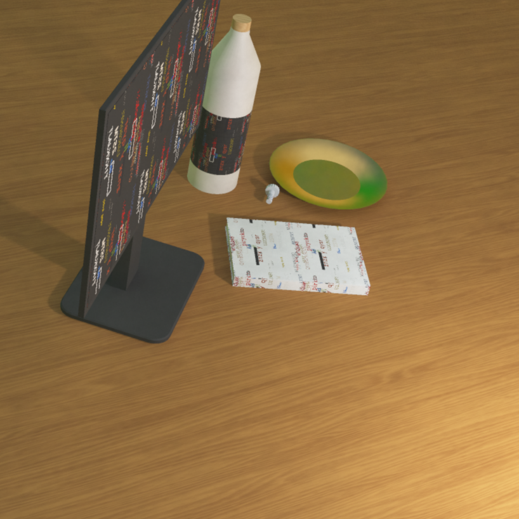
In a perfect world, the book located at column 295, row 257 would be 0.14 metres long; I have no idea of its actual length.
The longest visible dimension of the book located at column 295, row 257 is 0.22 metres.
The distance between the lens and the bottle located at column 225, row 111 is 1.81 metres.
